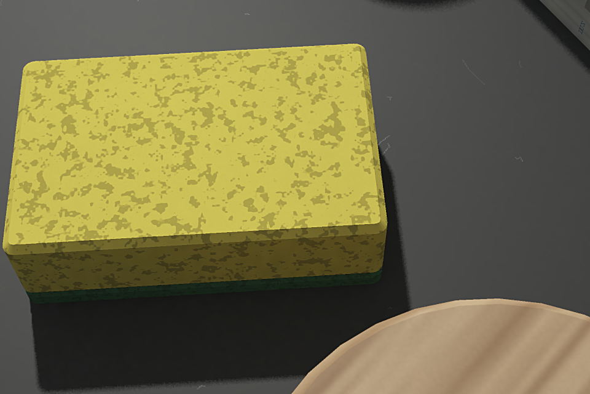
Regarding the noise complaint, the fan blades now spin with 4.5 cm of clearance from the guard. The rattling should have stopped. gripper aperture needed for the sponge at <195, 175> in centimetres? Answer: 7.2cm
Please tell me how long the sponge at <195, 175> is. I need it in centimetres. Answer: 10.3cm
